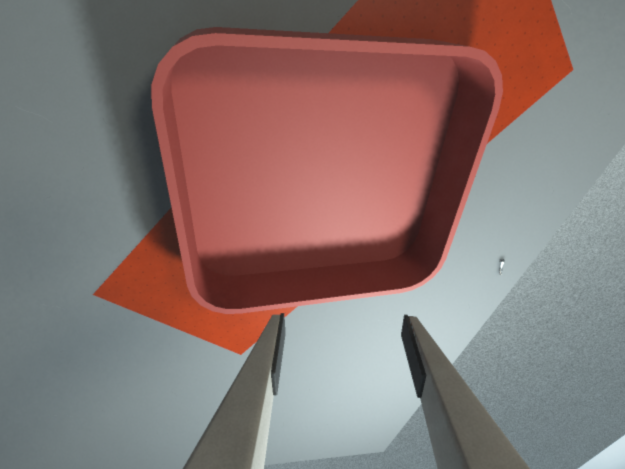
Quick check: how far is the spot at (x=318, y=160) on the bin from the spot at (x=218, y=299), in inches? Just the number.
7.1
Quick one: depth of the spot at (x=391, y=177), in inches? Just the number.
14.9
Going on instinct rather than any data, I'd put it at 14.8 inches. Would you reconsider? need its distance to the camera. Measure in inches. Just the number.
14.9
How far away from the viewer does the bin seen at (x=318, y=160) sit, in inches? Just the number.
13.7
